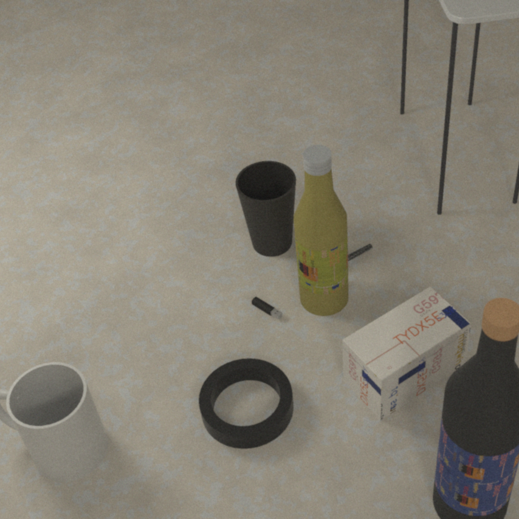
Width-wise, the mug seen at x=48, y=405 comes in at 79 mm.
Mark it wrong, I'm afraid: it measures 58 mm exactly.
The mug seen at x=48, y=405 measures 58 mm across.
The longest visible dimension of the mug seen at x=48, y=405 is 94 mm.
